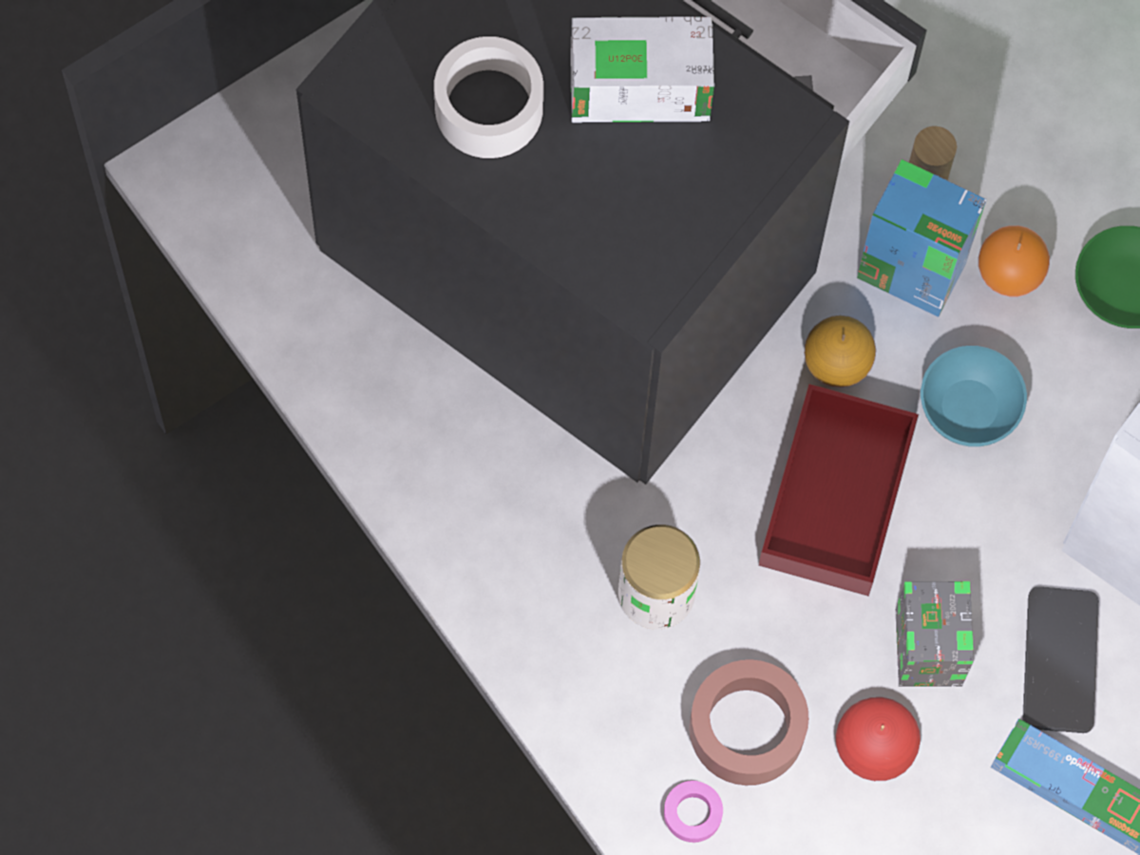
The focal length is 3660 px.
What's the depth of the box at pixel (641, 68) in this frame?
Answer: ~10.6 feet
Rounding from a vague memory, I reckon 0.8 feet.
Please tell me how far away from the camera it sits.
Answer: ~10.6 feet
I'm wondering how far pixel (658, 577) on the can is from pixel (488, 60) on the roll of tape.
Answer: ~1.7 feet
